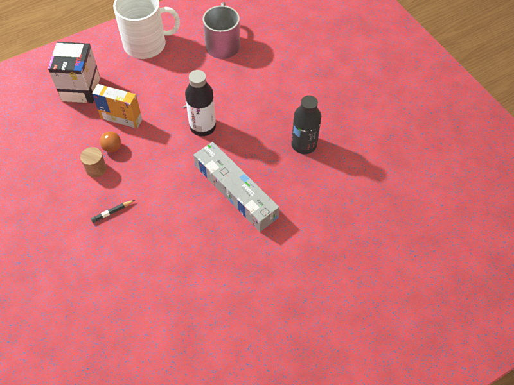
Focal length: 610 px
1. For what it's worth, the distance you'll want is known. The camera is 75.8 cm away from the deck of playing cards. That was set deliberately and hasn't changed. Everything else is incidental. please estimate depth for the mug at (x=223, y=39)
124.9 cm, roughly.
